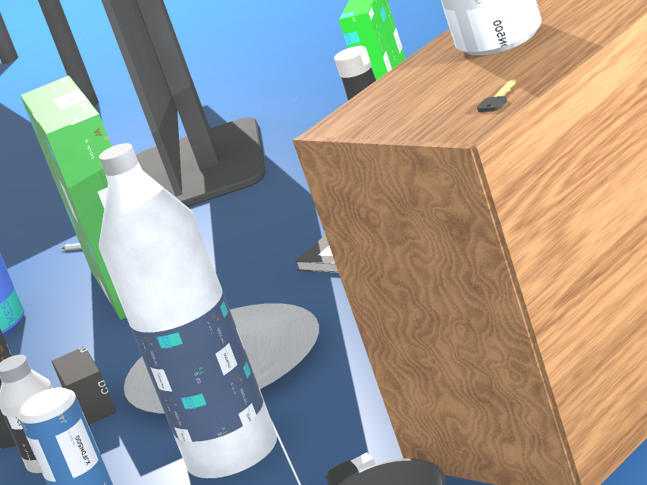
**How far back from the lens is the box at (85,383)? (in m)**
2.03

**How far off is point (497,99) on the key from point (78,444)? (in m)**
0.49

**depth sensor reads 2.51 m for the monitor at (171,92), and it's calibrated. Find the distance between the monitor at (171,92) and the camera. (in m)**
2.51

